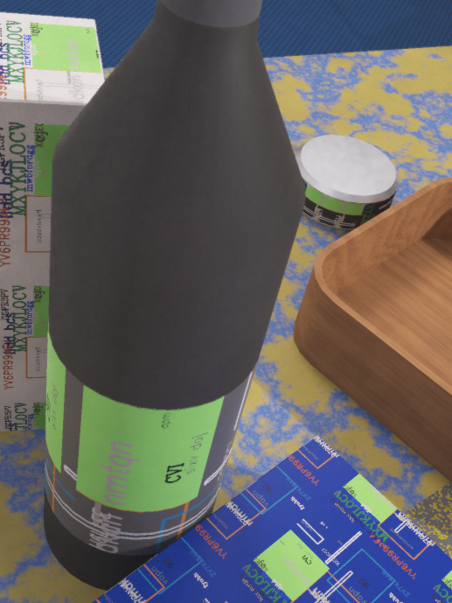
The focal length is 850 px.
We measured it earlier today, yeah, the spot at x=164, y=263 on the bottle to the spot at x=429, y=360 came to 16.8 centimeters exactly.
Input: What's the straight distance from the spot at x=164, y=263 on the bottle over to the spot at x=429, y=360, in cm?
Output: 16.8
